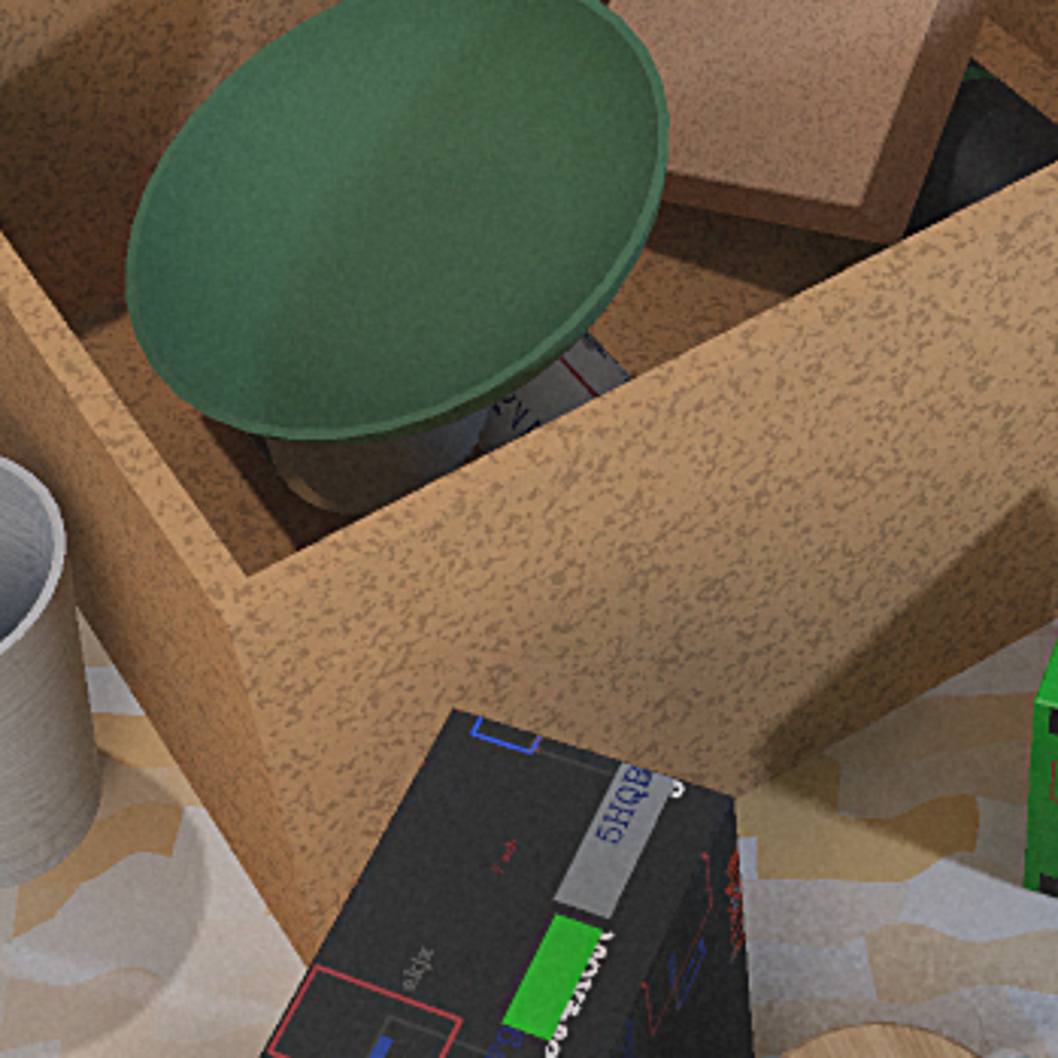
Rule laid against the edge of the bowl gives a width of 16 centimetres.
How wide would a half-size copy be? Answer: 8 centimetres
